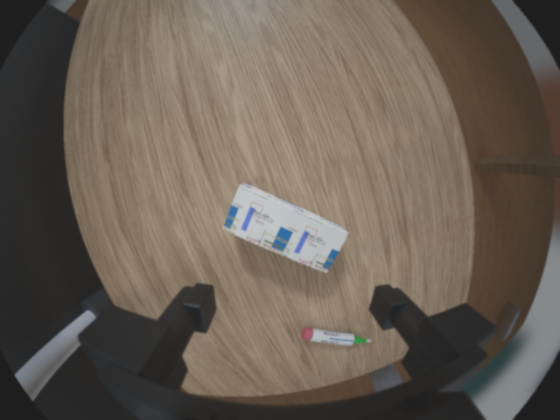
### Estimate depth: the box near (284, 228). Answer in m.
0.181 meters.

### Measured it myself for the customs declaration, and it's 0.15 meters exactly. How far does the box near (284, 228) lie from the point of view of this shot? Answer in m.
0.15 meters.

